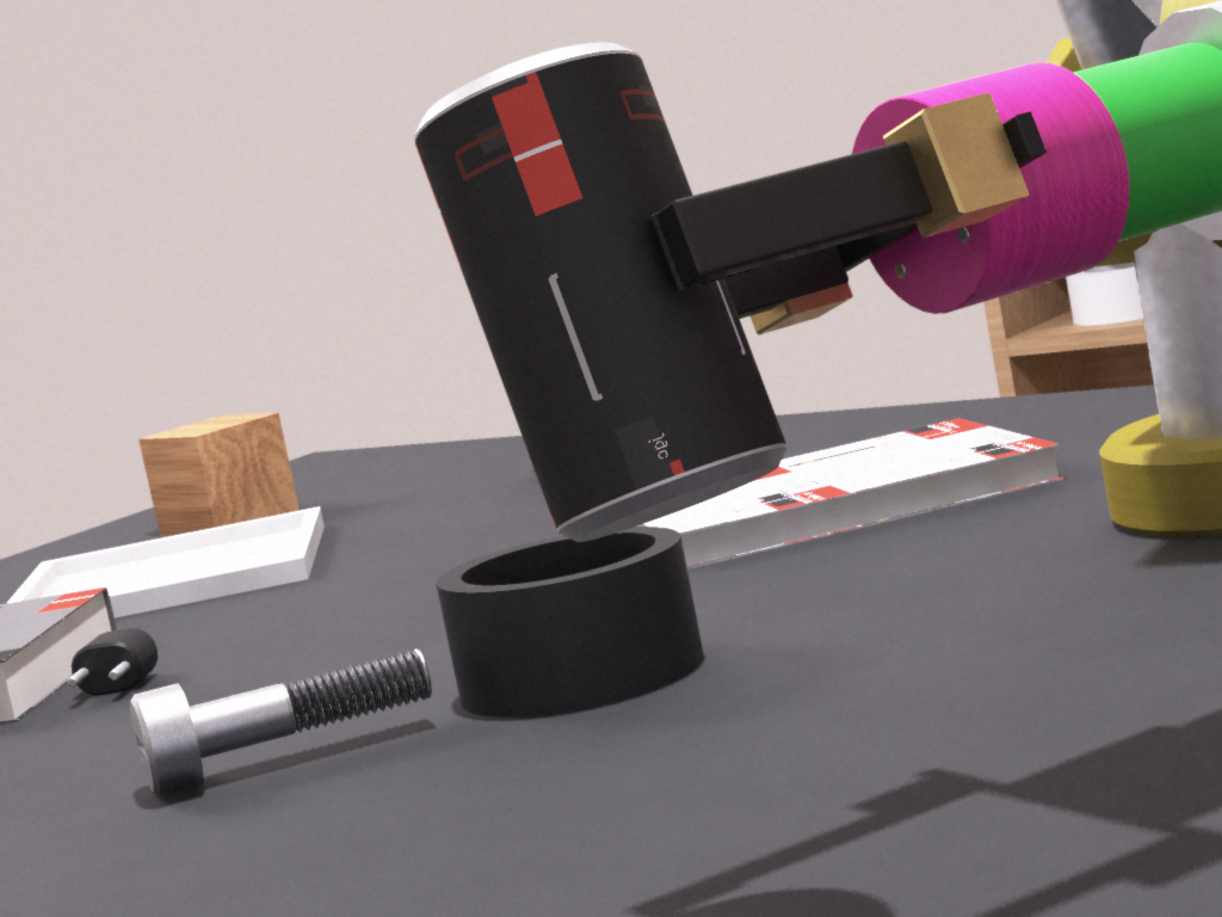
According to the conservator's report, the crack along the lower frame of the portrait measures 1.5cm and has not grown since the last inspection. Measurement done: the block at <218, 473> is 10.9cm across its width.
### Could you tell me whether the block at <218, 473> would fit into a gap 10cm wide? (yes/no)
No.

